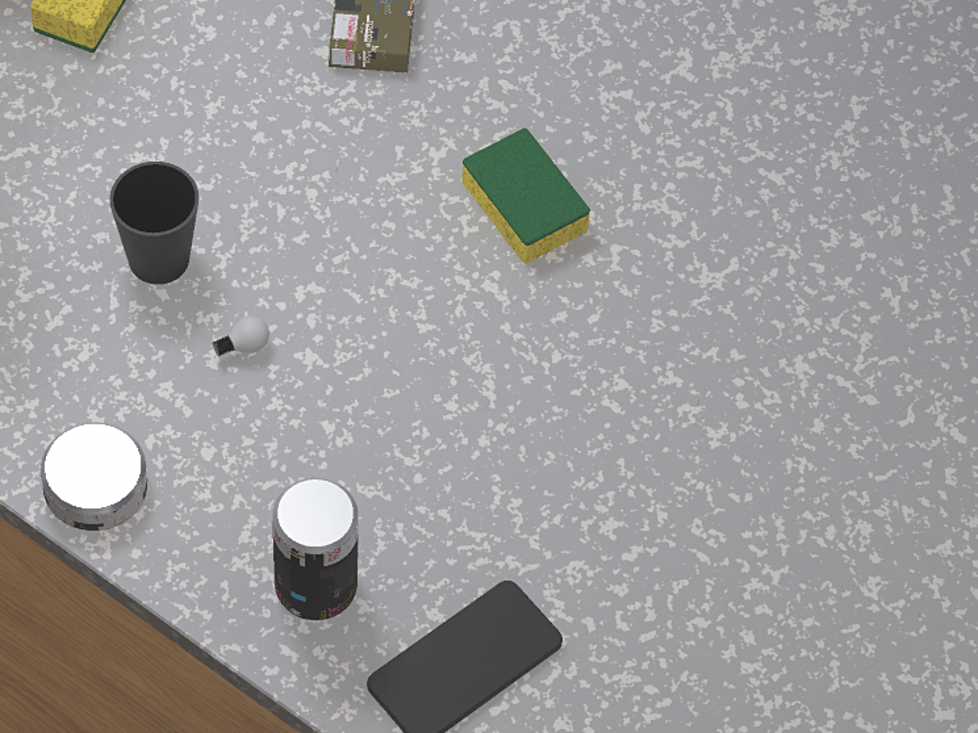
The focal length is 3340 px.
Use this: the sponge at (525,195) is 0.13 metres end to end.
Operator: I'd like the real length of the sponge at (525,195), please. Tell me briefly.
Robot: 0.13 metres.
